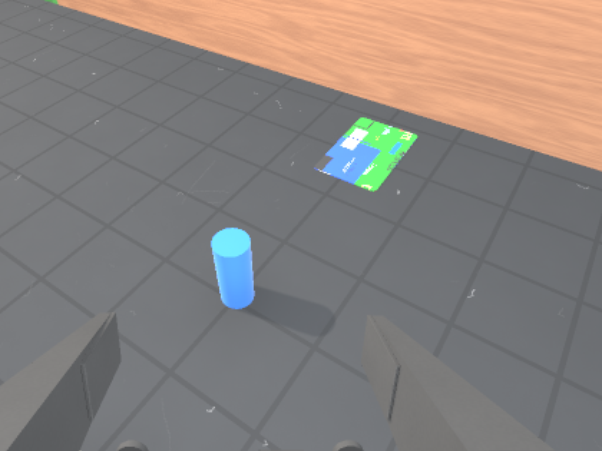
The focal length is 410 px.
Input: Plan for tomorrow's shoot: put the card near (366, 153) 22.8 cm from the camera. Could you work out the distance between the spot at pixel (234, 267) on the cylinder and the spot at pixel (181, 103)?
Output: 24.8 cm
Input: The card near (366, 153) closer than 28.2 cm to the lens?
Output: no
